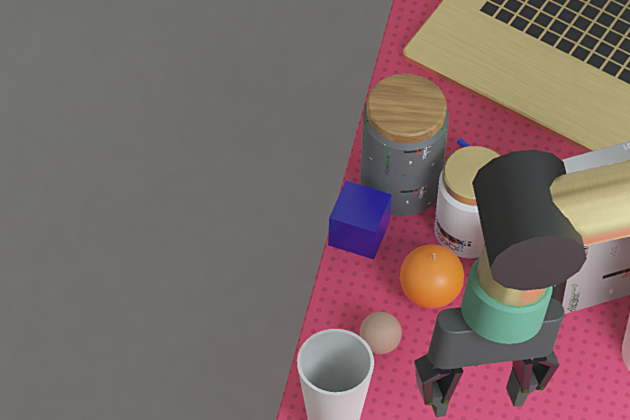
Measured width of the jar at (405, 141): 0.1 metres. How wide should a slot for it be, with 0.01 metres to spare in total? That would be 0.11 metres.
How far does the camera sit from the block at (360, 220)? That's 2.55 metres.
